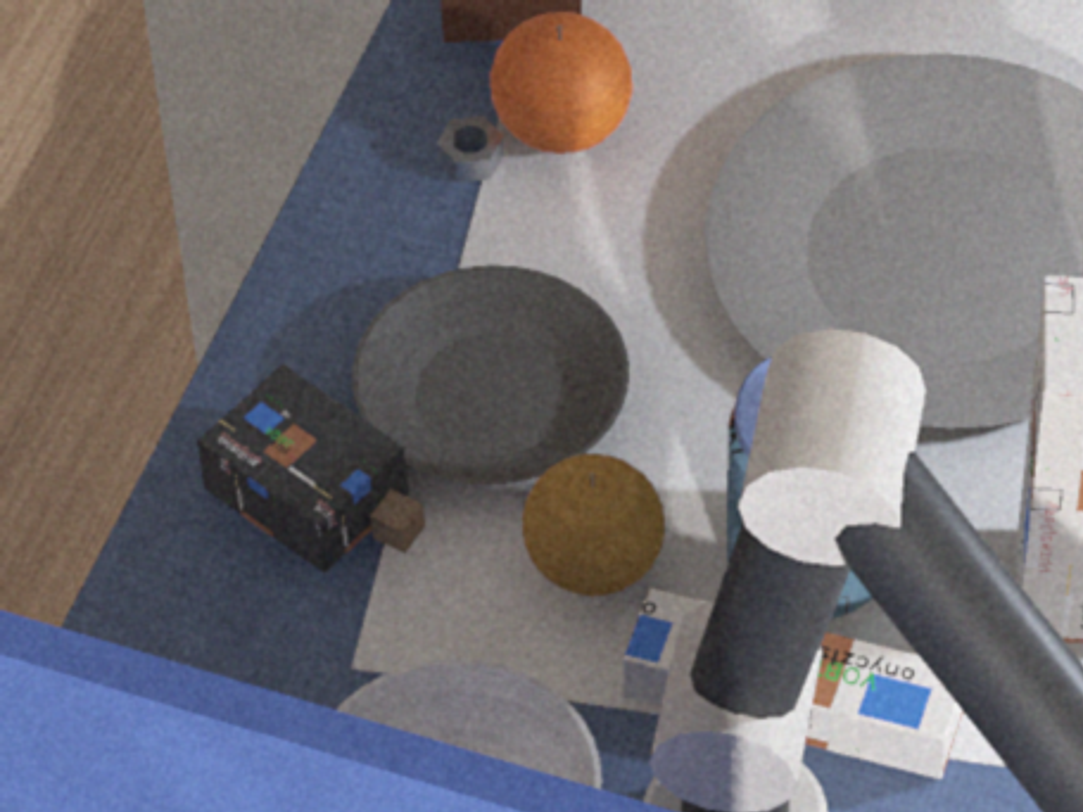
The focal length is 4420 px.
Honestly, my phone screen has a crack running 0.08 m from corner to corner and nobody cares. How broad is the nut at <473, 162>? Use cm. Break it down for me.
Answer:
Depth: about 244.5 cm
Edge pixels: (438, 149), (502, 149)
Span in pixels = 502 - 438 = 64 px
Actual span = depth * span in pixels / focal length = 244.5 * 64 / 4420 = 3.5 cm
